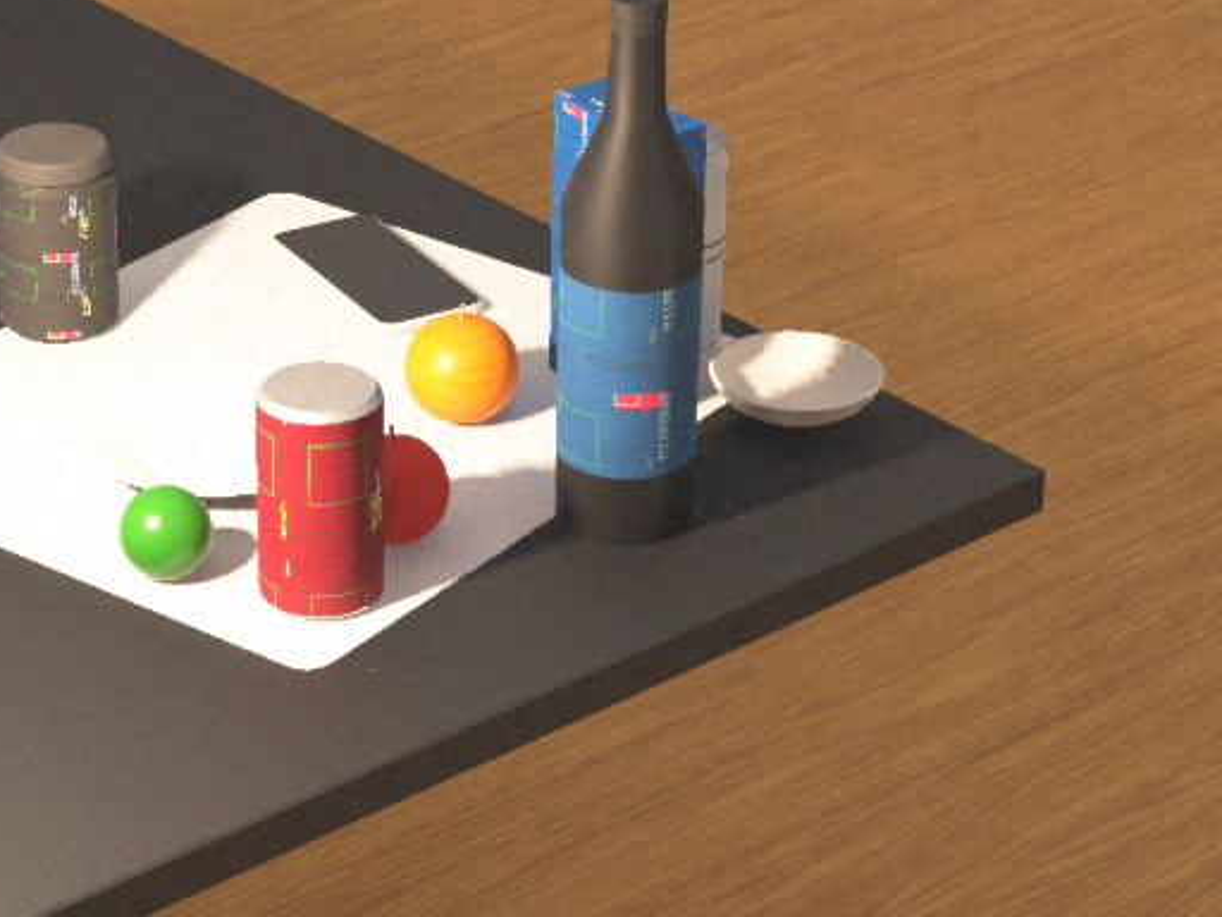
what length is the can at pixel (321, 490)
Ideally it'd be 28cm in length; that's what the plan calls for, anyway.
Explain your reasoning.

Distance: about 193.7 cm
Opposite edges: (319, 361), (319, 619)
Size in pixels = 619 - 361 = 258 px
Focal length: about 3760 px
Actual size = distance * size in pixels / focal length = 193.7 * 258 / 3760 = 13.3 cm
